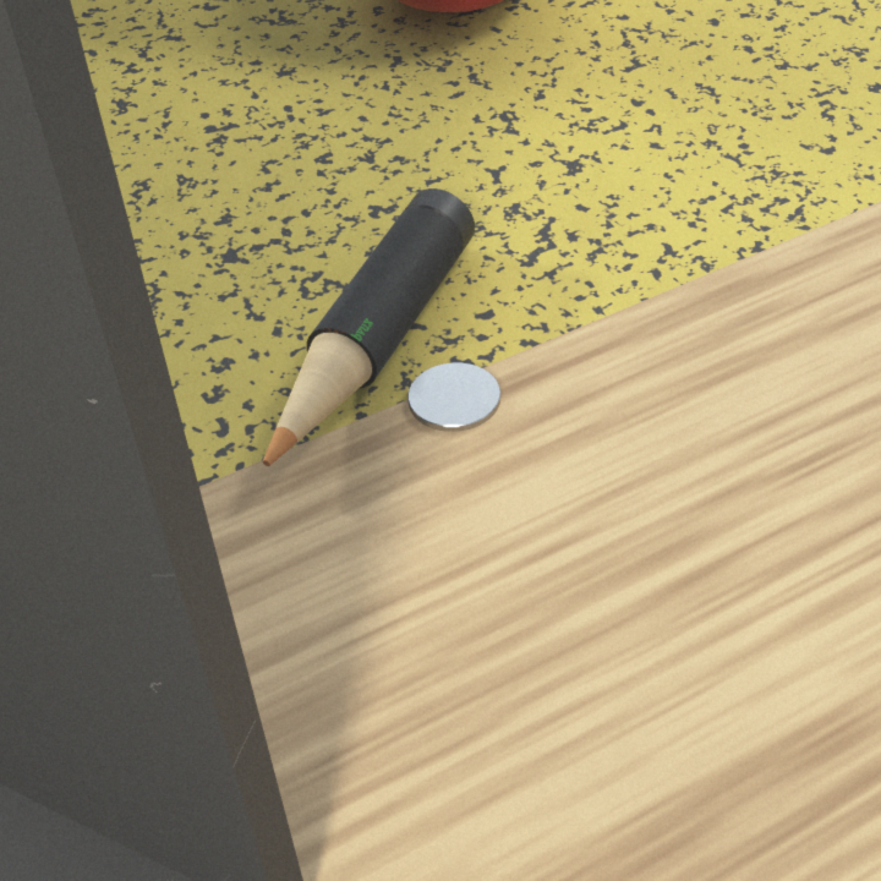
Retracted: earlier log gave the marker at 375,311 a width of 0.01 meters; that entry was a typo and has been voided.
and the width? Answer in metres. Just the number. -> 0.017
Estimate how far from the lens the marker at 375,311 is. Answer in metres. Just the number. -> 0.349
